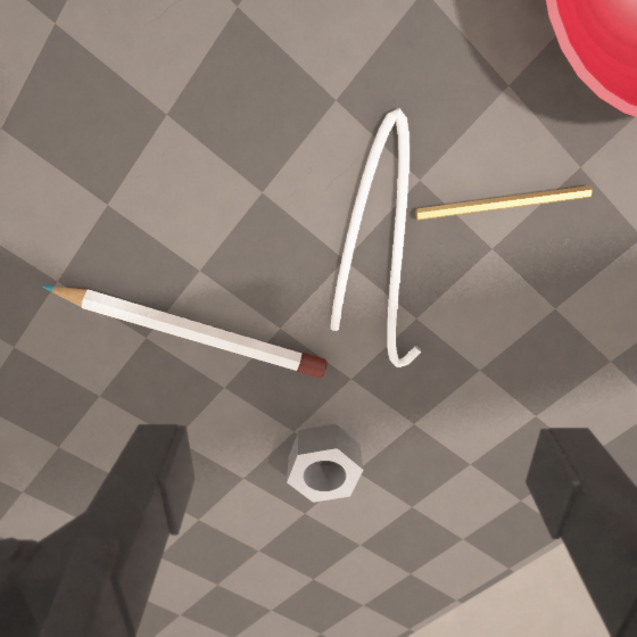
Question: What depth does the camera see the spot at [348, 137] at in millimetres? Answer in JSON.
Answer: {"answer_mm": 207}

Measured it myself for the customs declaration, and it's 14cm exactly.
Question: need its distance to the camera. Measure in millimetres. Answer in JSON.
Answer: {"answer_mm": 140}

